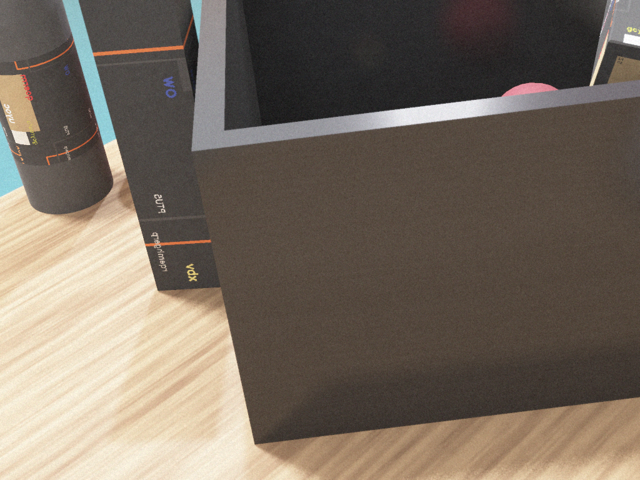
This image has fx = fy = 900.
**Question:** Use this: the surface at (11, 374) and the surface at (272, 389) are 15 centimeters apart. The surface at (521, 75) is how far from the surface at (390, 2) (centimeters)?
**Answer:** 10 centimeters.

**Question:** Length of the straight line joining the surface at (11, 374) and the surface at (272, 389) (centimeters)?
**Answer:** 15 centimeters.

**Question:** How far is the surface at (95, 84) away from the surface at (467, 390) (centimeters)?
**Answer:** 232 centimeters.

